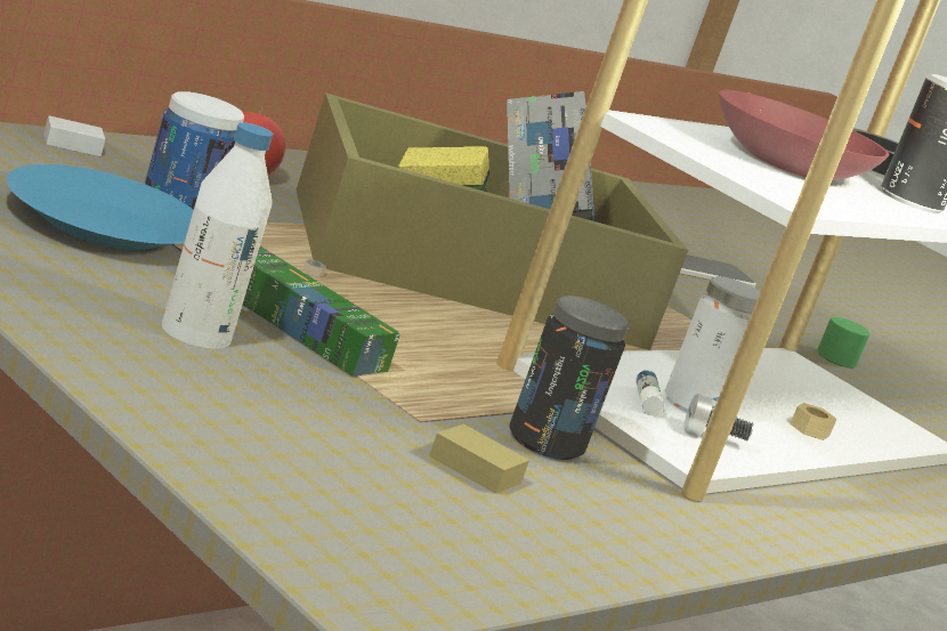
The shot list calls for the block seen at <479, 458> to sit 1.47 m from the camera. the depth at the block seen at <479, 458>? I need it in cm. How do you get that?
Physical size ≈ 7.8 cm
Edges: (436, 434), (520, 481)
Size in the image = √((520 − 436)² + (481 − 434)²) = 96 px
Focal length ≈ 1720 px
Distance from the camera = focal length × physical size / size in the image = 1720 × 7.8 / 96 = 139.8 cm
